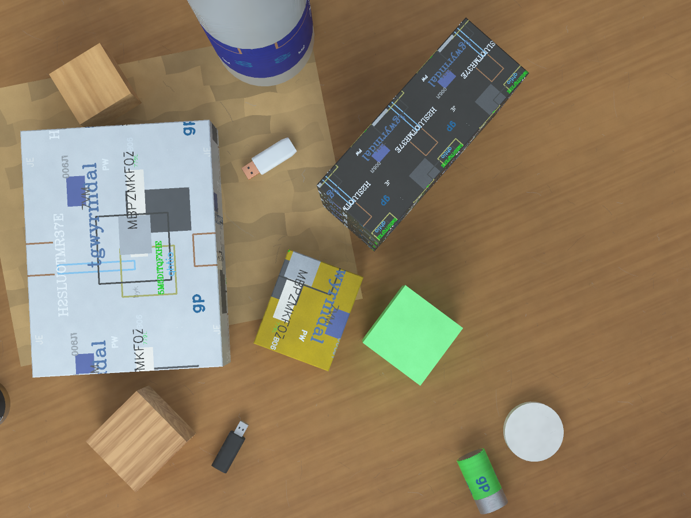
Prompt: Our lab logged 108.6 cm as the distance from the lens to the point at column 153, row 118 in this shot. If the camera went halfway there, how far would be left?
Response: 54.3 cm

